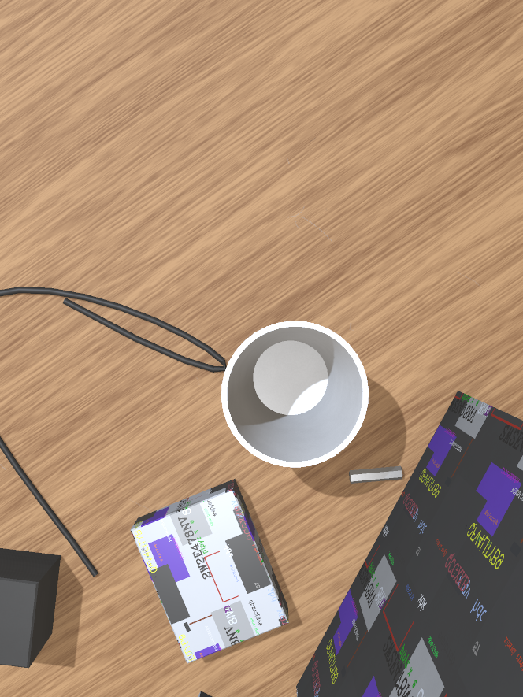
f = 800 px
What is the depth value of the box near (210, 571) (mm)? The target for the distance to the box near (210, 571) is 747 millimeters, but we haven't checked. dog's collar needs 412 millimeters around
Roughly 490 mm.
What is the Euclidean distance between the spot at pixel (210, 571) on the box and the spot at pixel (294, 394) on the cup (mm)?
Straight line: 121 mm.
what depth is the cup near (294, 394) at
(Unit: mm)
About 509 mm from the camera.
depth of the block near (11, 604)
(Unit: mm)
The camera is 470 mm from the block near (11, 604).
